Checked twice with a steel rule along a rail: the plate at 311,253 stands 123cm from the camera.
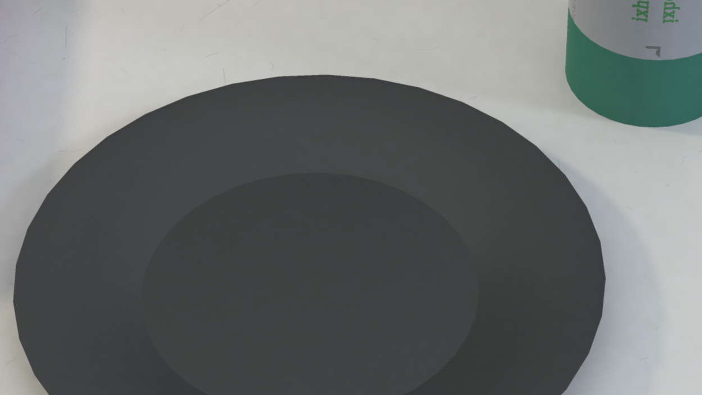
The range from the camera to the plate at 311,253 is 123cm.
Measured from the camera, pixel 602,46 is 127cm away.
